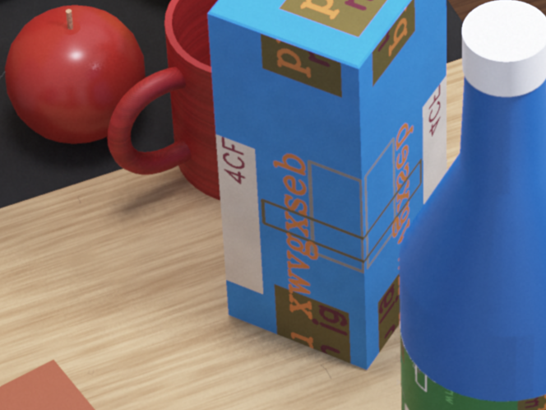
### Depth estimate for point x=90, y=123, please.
Approximately 1.59 m.

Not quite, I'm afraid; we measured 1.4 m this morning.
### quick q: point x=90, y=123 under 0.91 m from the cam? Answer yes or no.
No

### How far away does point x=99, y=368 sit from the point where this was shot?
That's 1.34 m.

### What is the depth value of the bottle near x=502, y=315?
The depth is 1.13 m.

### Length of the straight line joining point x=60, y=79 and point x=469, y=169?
It comes to 0.32 m.

